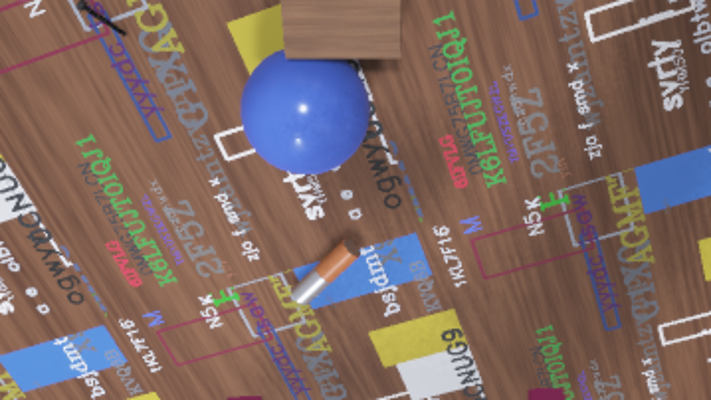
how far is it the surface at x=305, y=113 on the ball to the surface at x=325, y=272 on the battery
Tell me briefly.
It's about 0.133 m.
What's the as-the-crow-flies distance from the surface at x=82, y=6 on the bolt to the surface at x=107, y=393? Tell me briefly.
Looks like 0.272 m.
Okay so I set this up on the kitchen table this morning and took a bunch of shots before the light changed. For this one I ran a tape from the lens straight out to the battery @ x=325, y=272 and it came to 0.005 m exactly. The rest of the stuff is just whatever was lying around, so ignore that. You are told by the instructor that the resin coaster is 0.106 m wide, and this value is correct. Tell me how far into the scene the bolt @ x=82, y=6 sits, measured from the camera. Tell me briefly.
Close to 0.414 m.
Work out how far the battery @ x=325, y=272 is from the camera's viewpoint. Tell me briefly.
About 0.472 m, going by the photo. Is 0.005 m a typo?
